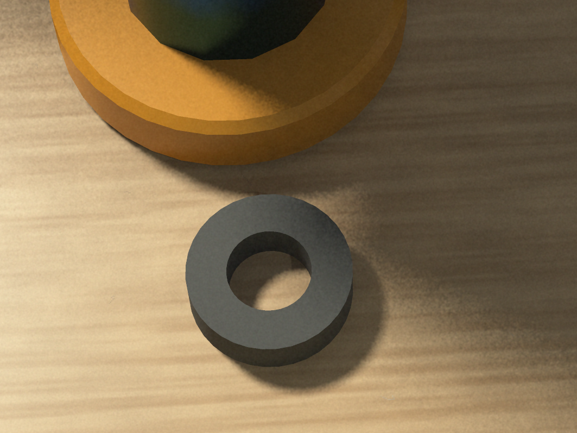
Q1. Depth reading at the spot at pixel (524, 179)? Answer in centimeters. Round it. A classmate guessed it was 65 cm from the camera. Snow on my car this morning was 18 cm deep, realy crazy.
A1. 88

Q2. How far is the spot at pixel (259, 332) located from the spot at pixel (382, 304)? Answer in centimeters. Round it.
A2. 5

